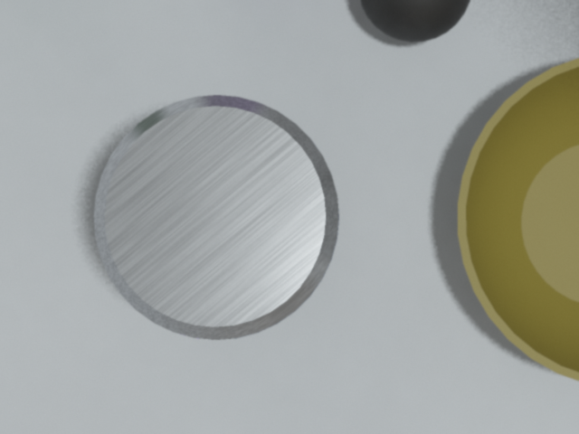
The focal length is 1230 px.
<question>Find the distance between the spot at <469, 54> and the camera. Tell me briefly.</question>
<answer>Maybe 47.8 cm.</answer>
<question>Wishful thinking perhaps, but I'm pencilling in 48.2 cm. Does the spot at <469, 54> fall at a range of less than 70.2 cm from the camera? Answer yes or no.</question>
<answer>Yes</answer>
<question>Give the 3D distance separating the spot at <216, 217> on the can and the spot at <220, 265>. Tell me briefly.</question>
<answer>I'd say 1.4 cm.</answer>
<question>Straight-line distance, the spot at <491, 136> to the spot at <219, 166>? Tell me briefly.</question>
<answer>Somewhere around 12.1 cm.</answer>
